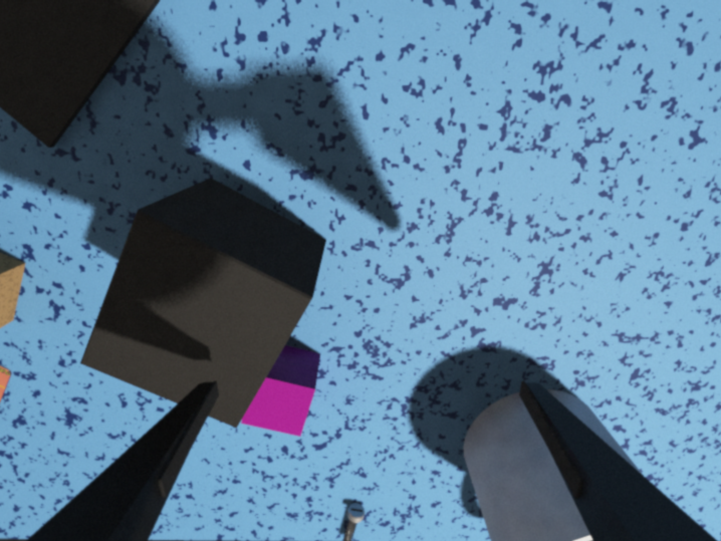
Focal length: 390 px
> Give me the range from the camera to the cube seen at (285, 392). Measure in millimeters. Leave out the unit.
194
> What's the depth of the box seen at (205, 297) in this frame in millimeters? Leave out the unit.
134
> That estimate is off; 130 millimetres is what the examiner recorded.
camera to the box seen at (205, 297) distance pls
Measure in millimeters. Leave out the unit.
130
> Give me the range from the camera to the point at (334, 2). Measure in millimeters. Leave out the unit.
157
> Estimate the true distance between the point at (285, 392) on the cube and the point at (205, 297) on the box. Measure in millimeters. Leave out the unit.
79
